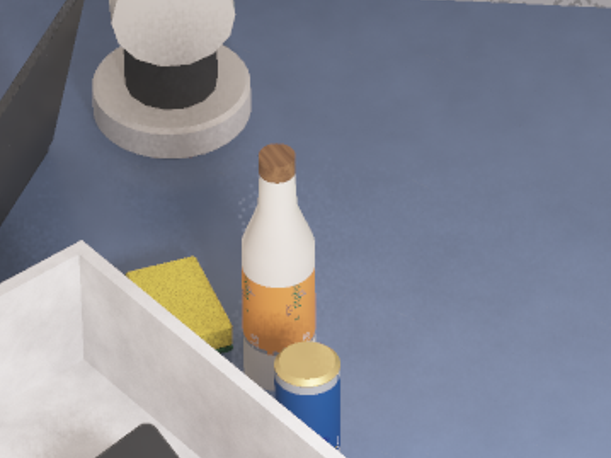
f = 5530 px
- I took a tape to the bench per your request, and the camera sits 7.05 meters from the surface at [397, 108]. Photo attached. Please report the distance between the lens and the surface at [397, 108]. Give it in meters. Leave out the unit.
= 7.05
